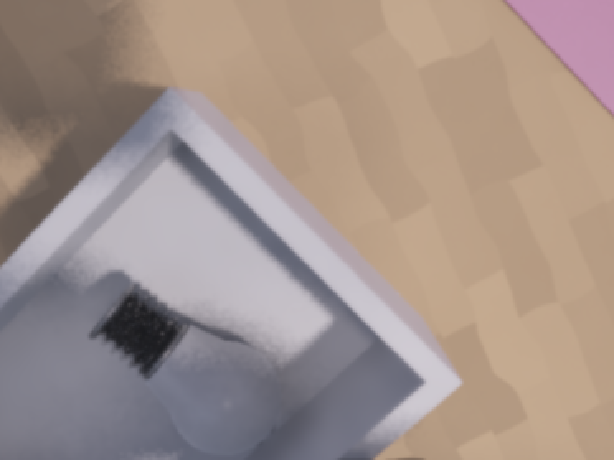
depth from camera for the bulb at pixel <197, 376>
121 millimeters.
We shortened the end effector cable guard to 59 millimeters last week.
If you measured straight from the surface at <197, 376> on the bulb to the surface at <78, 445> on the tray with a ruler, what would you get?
43 millimeters.
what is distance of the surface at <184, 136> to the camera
100 millimeters.
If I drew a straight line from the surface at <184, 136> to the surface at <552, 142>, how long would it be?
77 millimeters.
